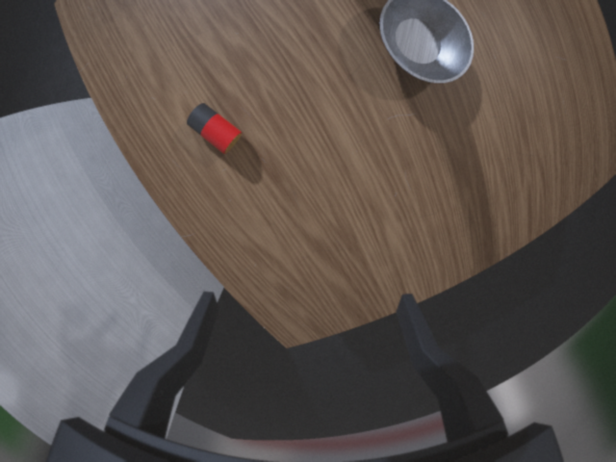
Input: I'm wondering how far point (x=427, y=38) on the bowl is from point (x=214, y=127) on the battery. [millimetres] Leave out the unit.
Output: 272
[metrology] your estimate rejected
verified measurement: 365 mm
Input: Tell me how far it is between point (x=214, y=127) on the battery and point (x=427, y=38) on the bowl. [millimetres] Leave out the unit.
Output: 365
